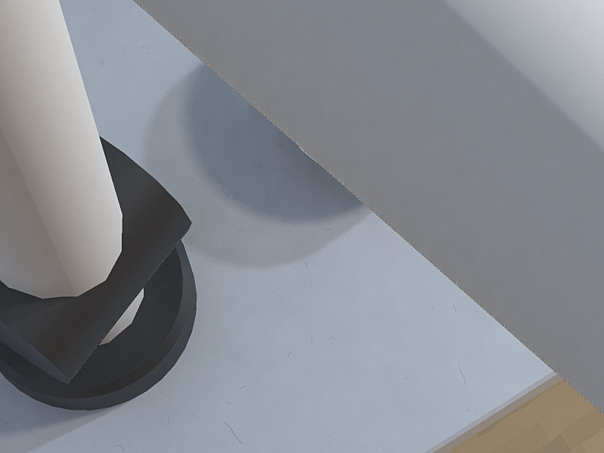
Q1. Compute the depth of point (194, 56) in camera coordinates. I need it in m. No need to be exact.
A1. Around 0.97 metres.

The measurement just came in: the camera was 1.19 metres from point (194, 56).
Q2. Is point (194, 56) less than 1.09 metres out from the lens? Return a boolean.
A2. False

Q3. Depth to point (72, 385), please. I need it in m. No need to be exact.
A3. 1.08 metres.

